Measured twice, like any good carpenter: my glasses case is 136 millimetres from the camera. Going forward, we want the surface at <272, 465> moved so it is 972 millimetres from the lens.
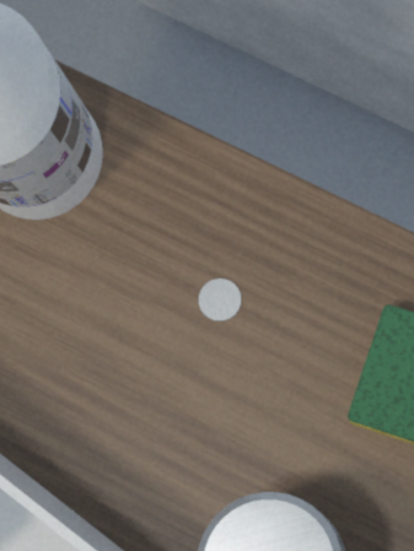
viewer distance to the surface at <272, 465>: 1138 millimetres
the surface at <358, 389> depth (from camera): 1113 millimetres
